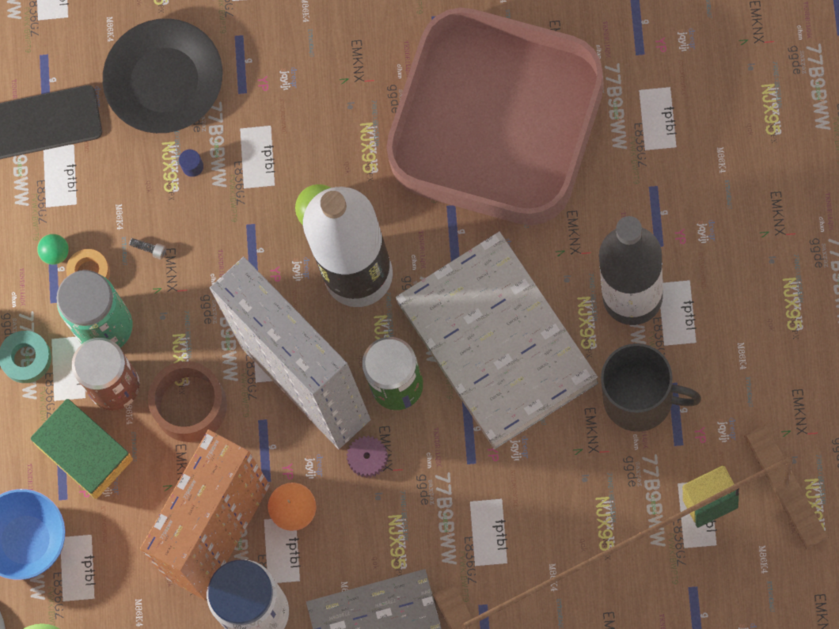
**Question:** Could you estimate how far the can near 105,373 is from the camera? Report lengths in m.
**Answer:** around 3.91 m

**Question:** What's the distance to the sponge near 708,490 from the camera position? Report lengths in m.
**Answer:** around 3.81 m

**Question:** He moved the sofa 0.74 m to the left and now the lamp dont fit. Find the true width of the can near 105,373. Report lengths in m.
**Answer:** around 0.06 m

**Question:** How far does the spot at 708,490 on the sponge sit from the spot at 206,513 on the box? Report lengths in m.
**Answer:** around 0.6 m

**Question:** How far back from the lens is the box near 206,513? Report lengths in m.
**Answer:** around 3.77 m

